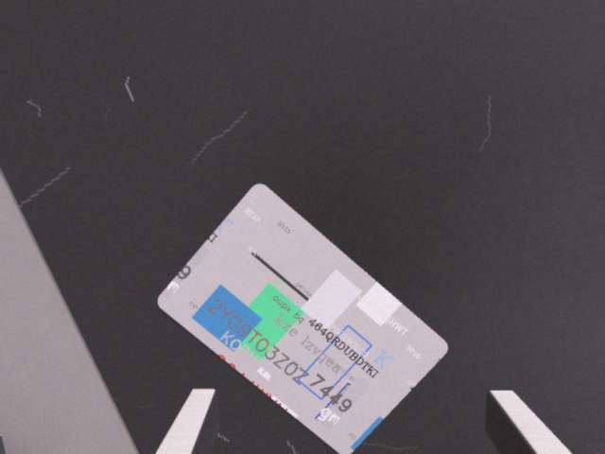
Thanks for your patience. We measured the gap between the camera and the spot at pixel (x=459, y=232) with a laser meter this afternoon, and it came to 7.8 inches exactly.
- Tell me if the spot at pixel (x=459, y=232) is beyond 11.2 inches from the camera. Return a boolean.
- False
